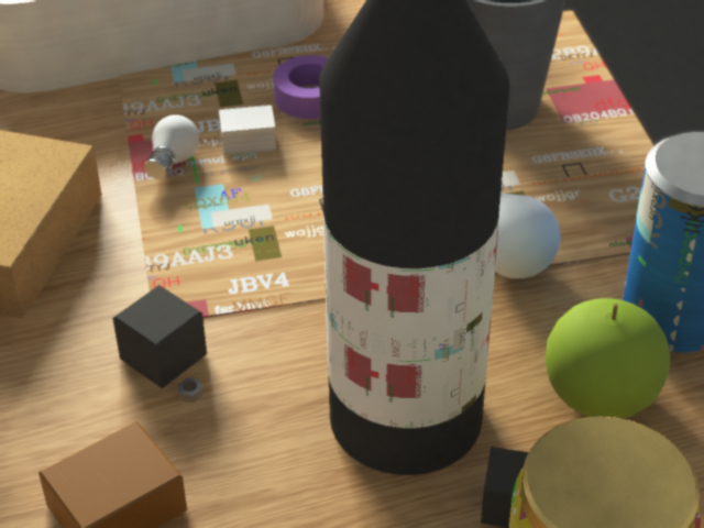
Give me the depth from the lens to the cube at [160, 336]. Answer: Roughly 31.2 inches.
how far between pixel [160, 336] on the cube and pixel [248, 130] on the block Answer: I'd say 8.7 inches.
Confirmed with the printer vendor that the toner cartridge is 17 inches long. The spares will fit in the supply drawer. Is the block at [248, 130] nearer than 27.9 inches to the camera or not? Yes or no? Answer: no
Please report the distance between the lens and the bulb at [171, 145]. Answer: Roughly 37.1 inches from the viewpoint.
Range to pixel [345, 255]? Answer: It's about 26.5 inches away.
